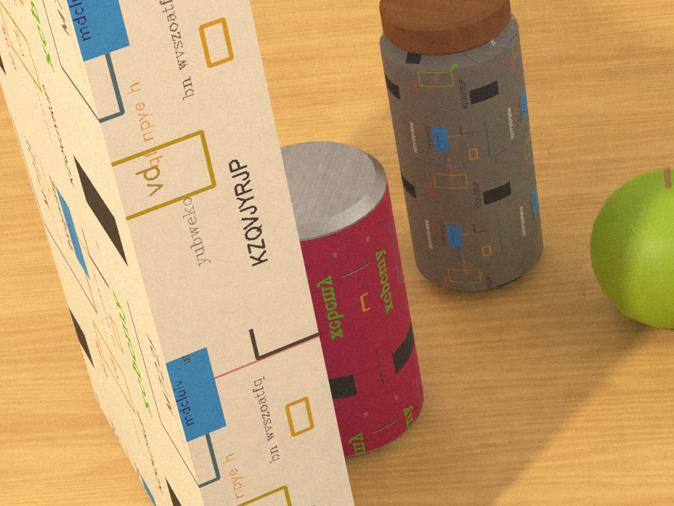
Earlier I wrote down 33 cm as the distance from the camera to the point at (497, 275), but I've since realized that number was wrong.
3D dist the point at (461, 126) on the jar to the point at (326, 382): 20.3 cm
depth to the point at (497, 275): 85.2 cm
